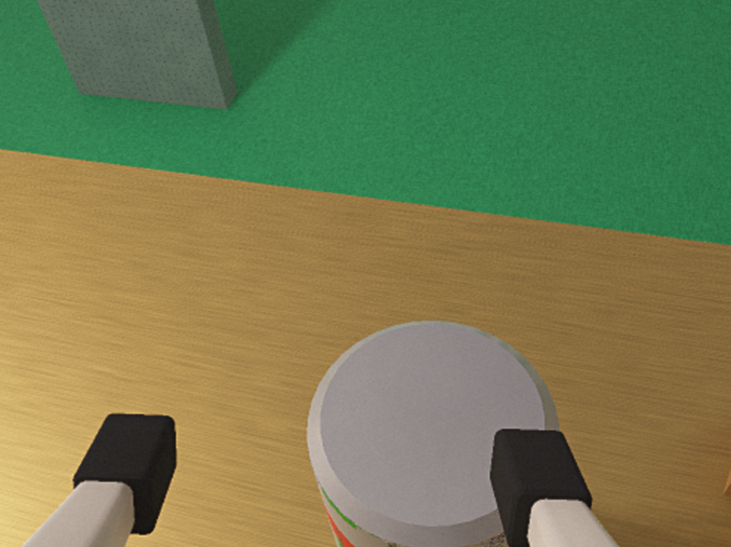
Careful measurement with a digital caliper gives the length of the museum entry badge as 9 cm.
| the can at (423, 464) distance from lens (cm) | 20 |
